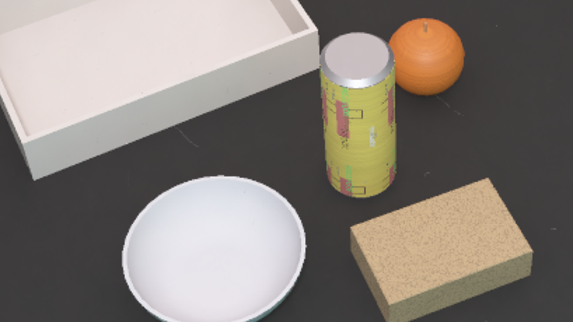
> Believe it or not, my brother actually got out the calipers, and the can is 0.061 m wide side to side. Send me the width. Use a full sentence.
Edge to edge, the can spans 0.061 m.
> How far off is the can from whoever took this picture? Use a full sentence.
The camera depth at the can is 1.181 m.
